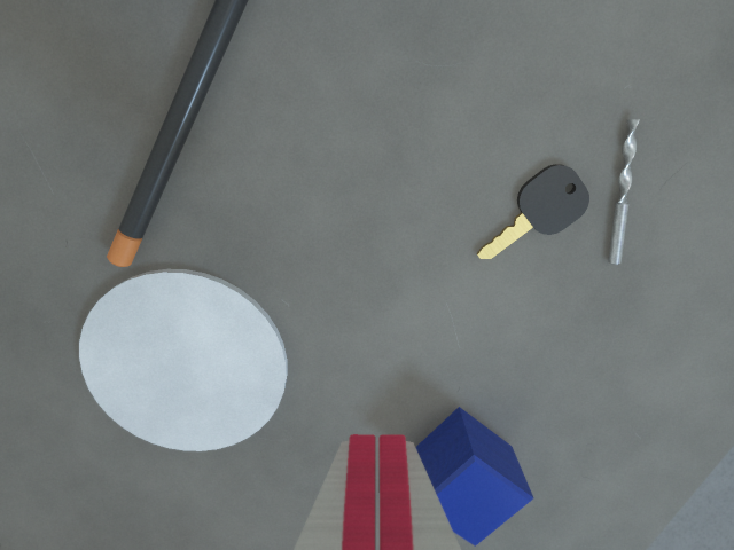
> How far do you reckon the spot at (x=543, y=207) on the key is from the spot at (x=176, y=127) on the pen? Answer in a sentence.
The straight-line distance between the spot at (x=543, y=207) on the key and the spot at (x=176, y=127) on the pen is 134 mm.
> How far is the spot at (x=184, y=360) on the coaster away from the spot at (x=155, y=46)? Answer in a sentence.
As the crow flies, the spot at (x=184, y=360) on the coaster to the spot at (x=155, y=46) is 119 mm.
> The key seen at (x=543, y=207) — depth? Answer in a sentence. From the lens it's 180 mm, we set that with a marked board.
The camera sees the key seen at (x=543, y=207) at a depth of 180 mm.
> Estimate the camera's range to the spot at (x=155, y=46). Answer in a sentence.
The spot at (x=155, y=46) is at a depth of 163 mm.
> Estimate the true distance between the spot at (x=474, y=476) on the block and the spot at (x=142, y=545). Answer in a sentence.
The 3D distance between the spot at (x=474, y=476) on the block and the spot at (x=142, y=545) comes to 174 mm.
